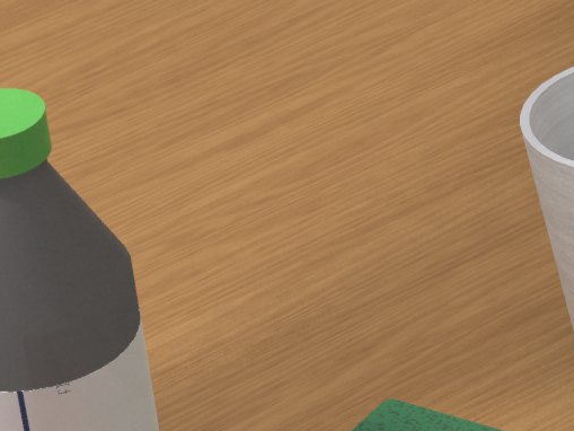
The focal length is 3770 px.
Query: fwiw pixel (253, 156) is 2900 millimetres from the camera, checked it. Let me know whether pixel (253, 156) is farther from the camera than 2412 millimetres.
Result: Yes.
